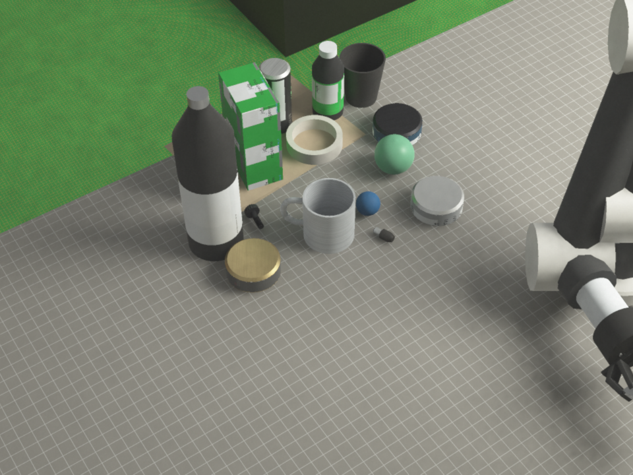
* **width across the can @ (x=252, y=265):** 0.08 meters.
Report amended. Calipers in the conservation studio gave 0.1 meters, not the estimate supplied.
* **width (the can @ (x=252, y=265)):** 0.1 meters.
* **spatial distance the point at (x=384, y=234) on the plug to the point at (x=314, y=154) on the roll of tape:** 0.24 meters.
